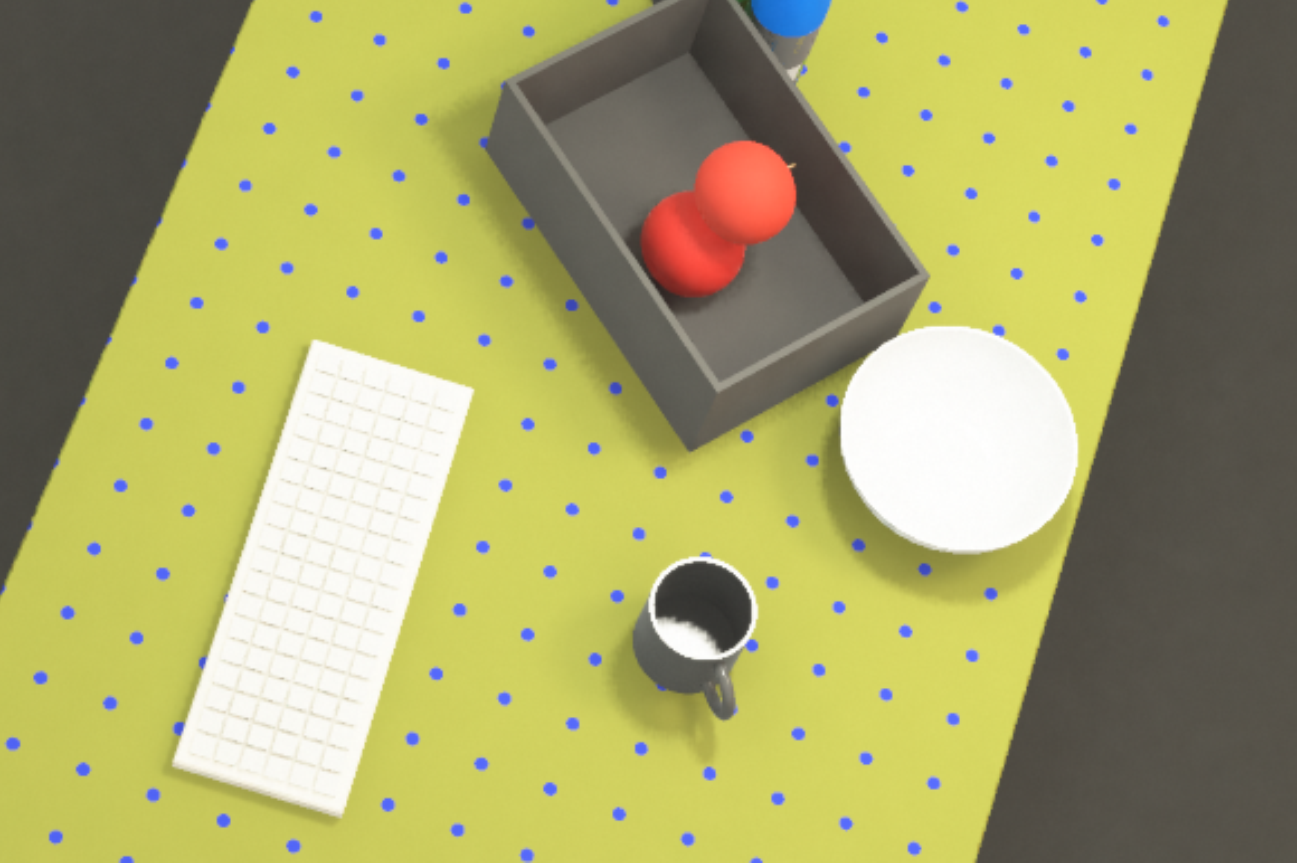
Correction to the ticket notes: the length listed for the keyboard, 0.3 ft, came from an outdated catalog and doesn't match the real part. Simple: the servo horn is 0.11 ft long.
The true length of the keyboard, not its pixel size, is 1.2 ft.
